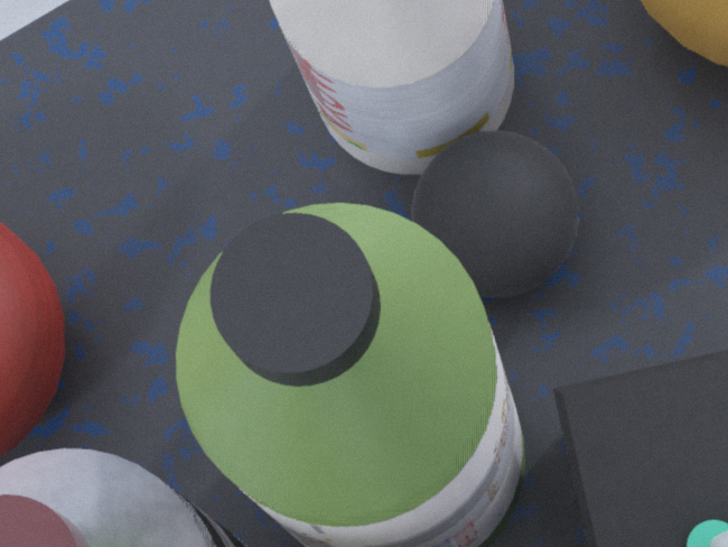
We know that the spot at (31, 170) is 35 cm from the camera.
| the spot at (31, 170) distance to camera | 35 cm |
